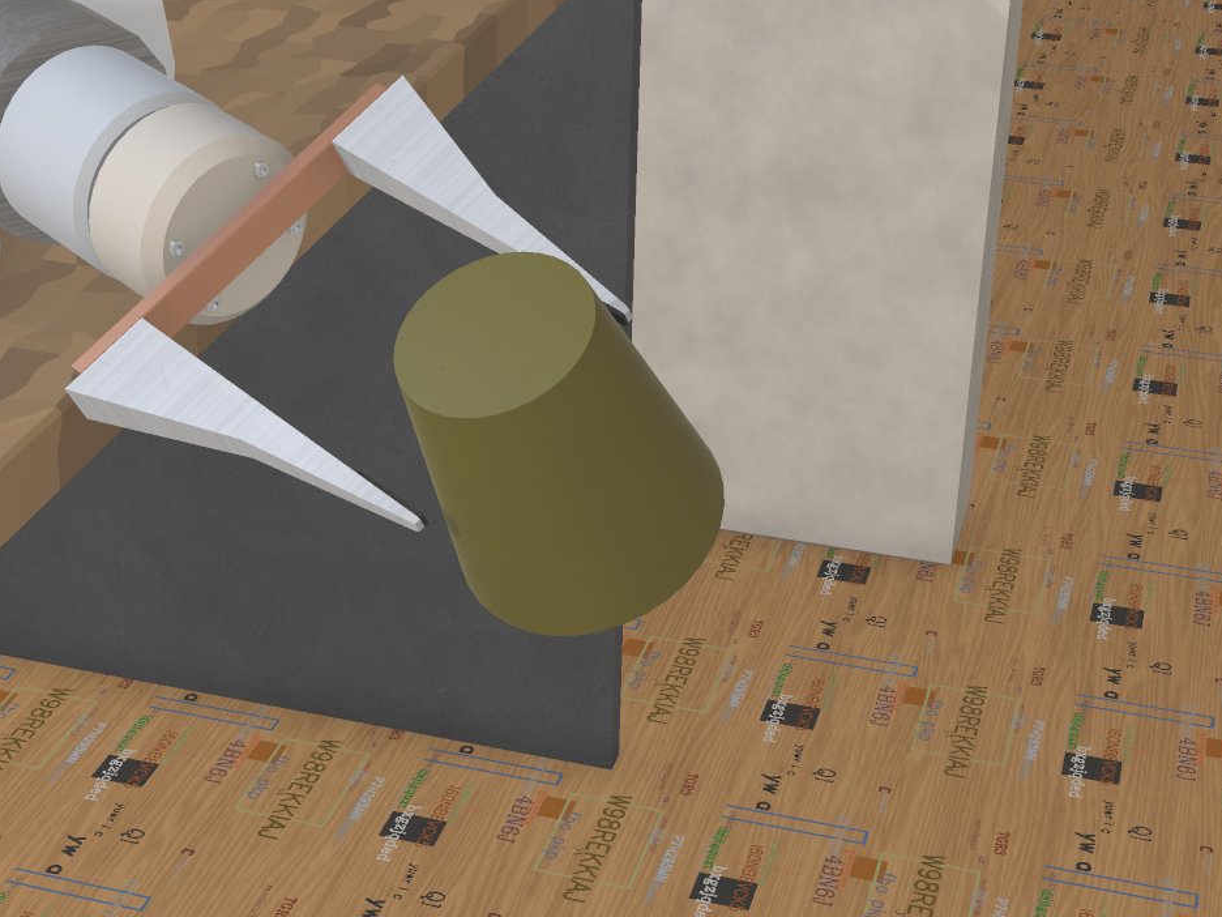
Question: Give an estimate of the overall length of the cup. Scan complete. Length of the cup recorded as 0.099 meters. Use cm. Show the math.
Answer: True size ~ 9.9 cm (from the question)
Answer: 9.9 cm
